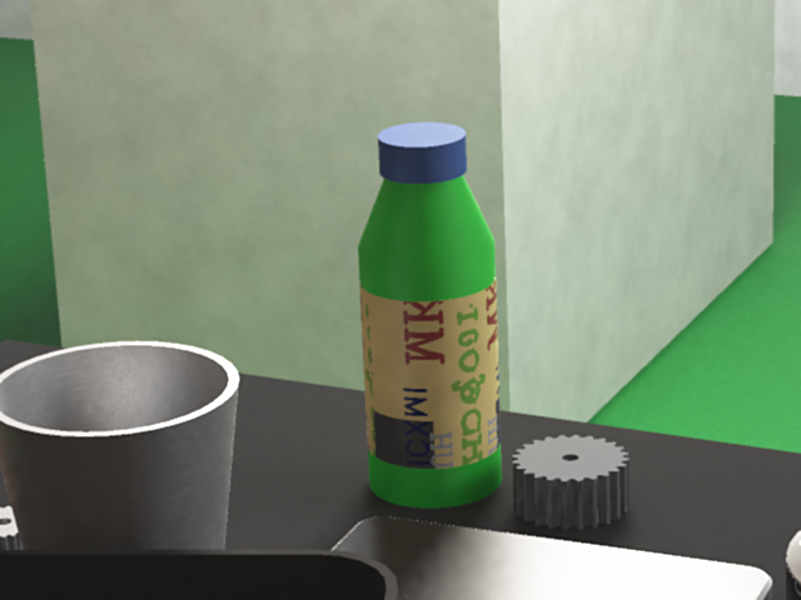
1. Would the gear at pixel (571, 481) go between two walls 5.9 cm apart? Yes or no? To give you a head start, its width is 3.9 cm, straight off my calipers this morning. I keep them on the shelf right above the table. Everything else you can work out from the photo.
Yes
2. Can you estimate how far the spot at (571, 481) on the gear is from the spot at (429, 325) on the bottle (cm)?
7.1 cm
